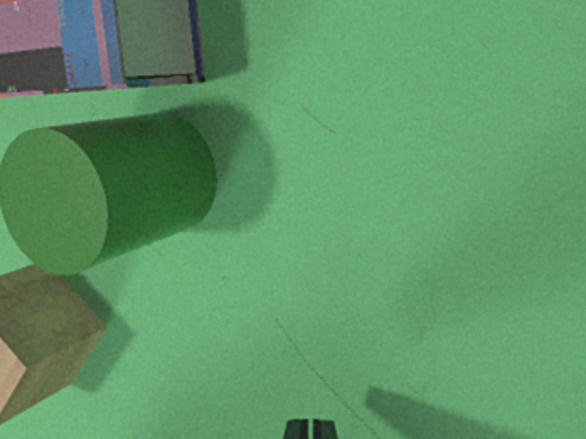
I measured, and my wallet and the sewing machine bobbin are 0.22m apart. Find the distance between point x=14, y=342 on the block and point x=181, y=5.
0.098m
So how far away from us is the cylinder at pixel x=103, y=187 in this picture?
0.134m
